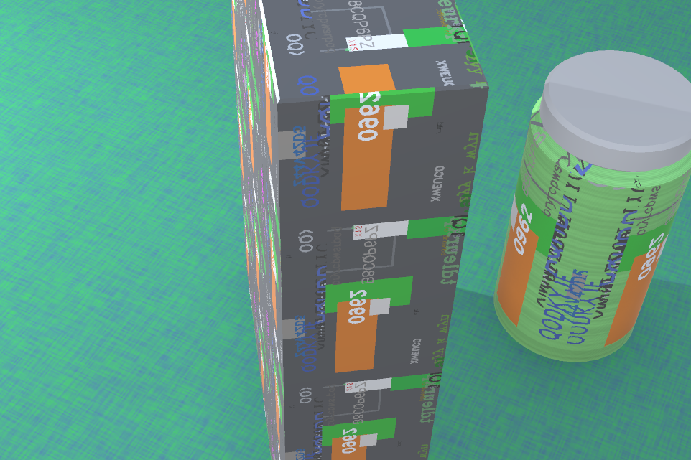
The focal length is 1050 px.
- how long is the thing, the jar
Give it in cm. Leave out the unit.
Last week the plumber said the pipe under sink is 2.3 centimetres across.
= 16.1
